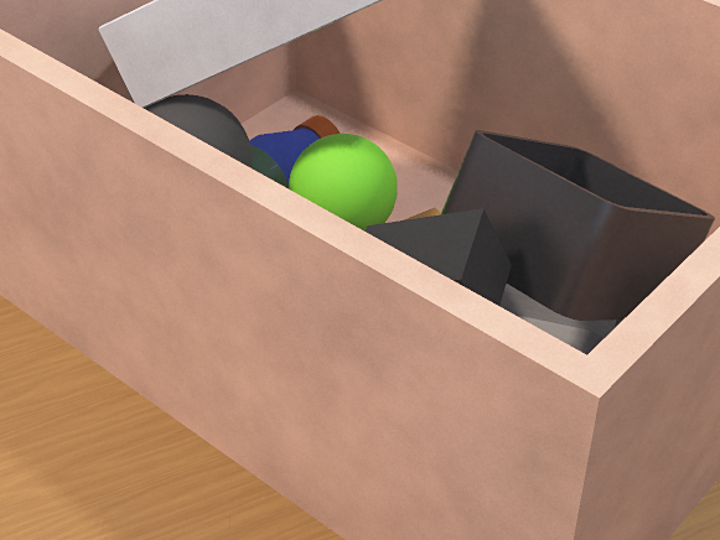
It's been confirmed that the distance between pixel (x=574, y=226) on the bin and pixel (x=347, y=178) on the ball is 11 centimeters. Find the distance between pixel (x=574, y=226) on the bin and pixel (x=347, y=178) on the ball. 11 centimeters.
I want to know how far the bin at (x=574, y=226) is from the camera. Roughly 39.7 centimeters.
